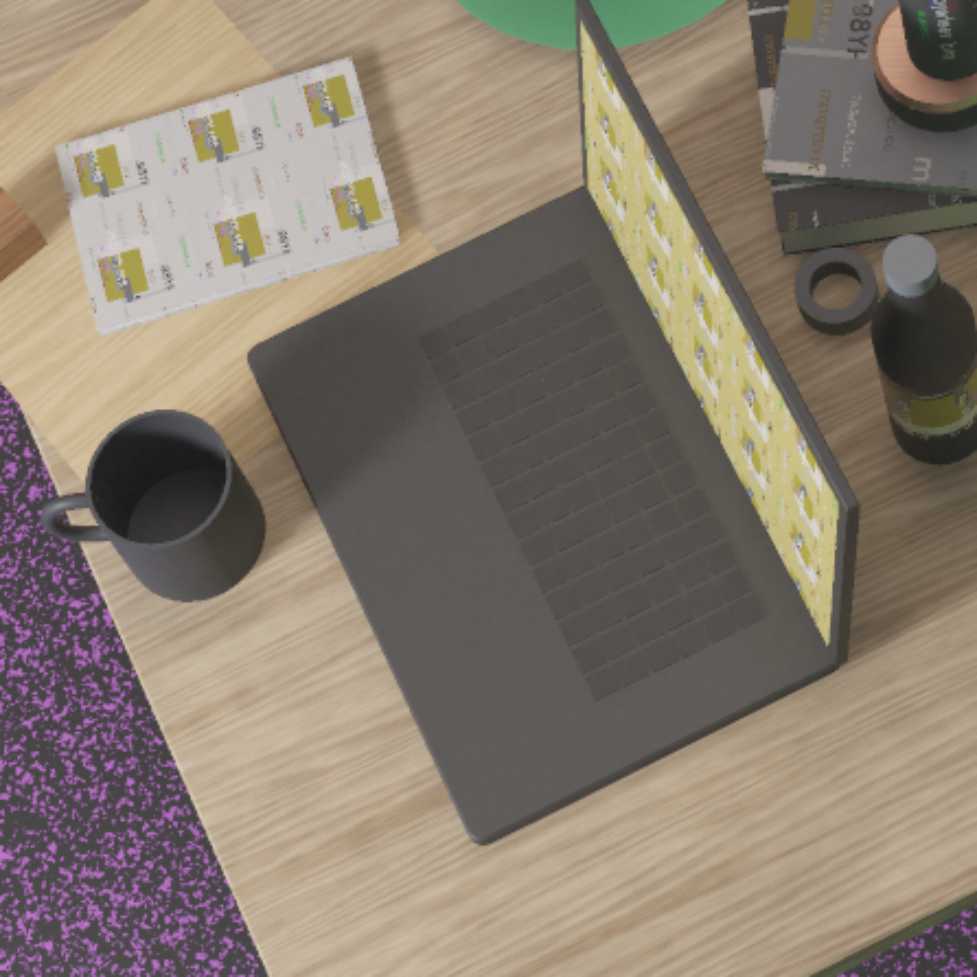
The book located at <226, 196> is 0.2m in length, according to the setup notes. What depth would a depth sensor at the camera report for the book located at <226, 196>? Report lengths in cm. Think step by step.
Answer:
Physical size: about 20.0 cm (given)
Edge pixels: (77, 241), (374, 151)
Apparent size = sqrt((374 - 77)^2 + (241 - 151)^2) = 310 px
Focal length: about 4140 px
Distance = focal length * physical size / apparent size = 4140 * 20.0 / 310 = 267.1 cm
